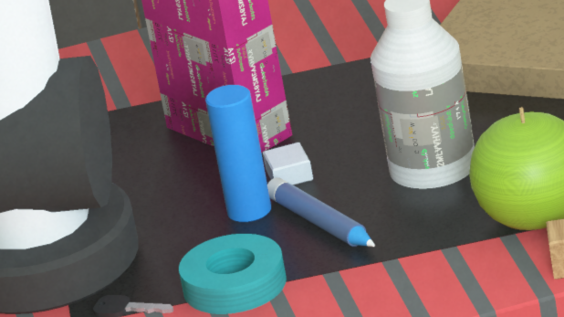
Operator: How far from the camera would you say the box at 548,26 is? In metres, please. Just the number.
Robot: 2.53
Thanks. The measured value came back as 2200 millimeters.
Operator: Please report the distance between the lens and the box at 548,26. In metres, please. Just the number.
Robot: 2.2
